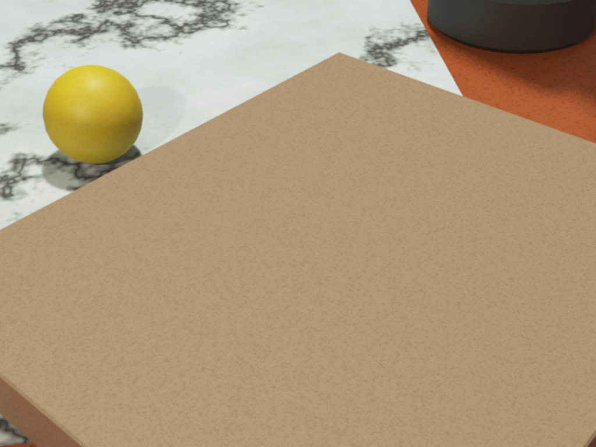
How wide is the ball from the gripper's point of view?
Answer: 4.4 centimeters
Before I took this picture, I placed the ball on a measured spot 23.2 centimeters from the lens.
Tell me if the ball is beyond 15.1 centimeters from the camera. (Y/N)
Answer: Y
